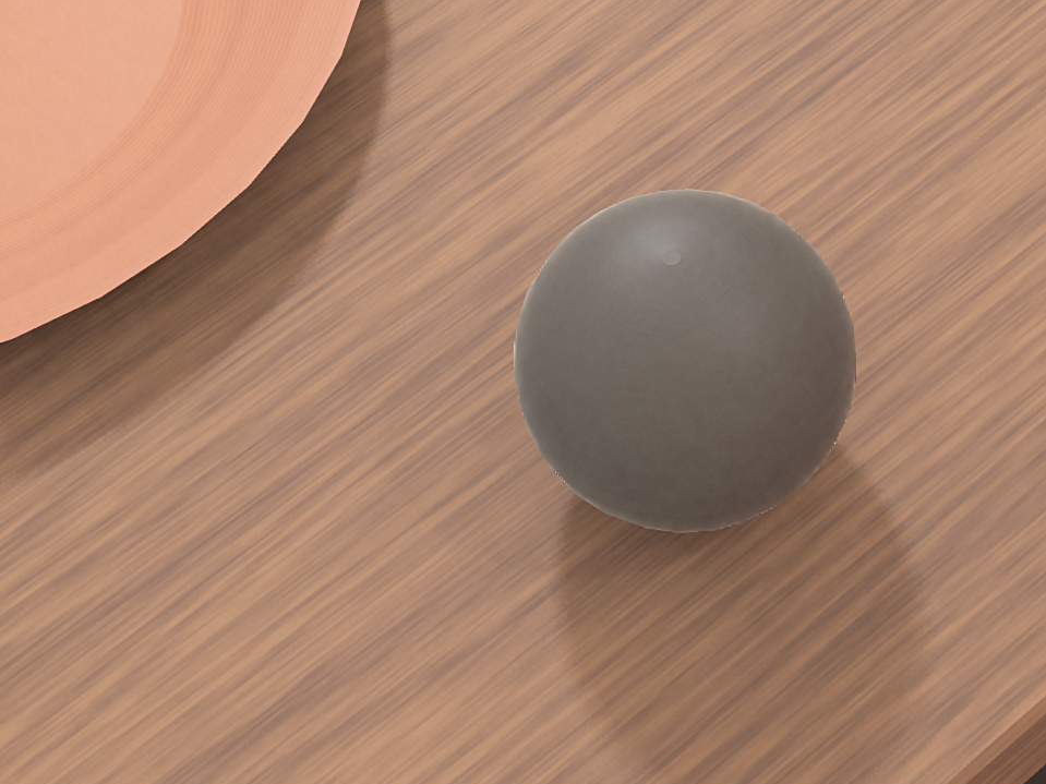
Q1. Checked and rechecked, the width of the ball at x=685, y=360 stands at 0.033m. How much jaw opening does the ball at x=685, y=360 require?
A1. 0.033m

